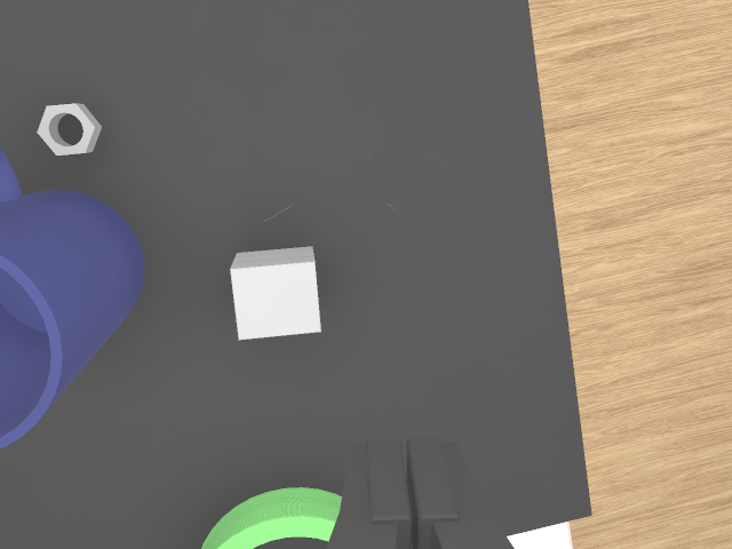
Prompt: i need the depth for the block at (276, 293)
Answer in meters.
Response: 0.258 m

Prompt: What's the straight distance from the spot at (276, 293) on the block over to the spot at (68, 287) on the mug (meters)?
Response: 0.083 m

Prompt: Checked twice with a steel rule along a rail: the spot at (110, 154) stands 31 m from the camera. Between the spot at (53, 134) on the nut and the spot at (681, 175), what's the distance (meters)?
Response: 1.222 m

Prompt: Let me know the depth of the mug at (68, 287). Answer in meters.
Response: 0.195 m

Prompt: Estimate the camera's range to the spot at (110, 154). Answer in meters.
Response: About 0.271 m, going by the photo. Is 31 m a typo?

